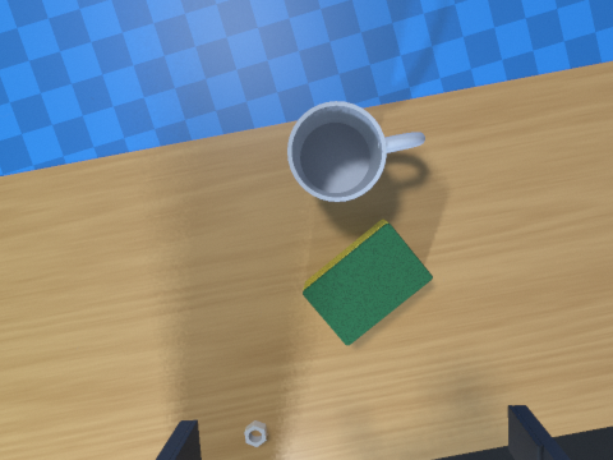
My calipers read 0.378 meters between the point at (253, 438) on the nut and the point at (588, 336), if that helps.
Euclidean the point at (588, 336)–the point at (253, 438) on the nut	0.378 meters
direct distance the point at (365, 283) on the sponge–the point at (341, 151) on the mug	0.134 meters
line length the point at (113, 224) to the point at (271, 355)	0.214 meters
